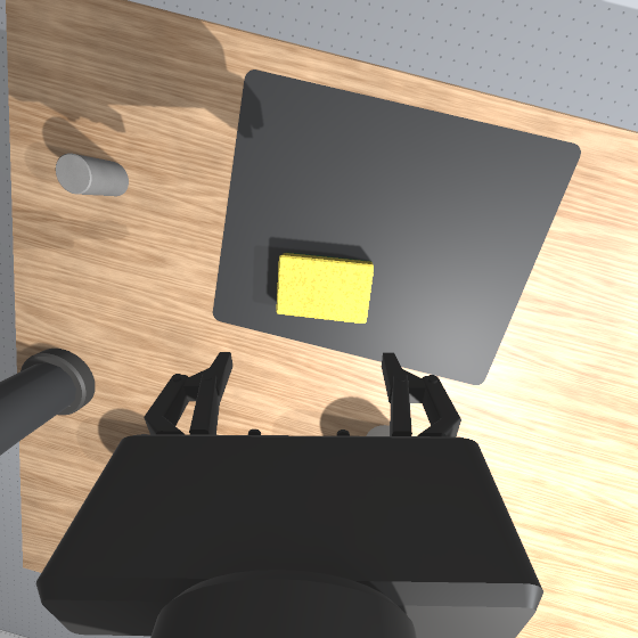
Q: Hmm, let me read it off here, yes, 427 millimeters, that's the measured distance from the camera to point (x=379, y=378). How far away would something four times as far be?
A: 1708 millimeters
